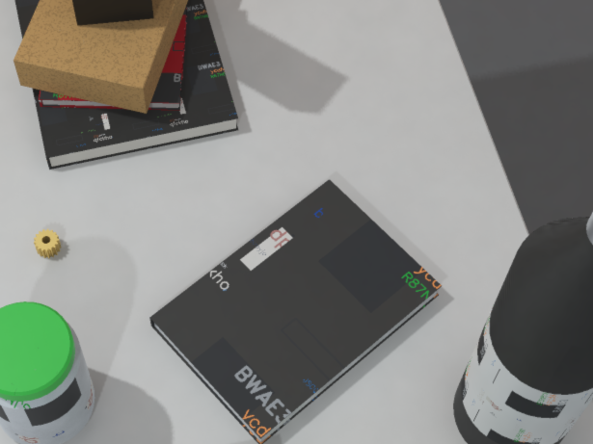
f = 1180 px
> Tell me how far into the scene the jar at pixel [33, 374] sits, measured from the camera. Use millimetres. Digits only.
804
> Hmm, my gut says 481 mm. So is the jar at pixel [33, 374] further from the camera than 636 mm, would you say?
Yes.
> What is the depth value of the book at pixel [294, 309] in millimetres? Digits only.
939
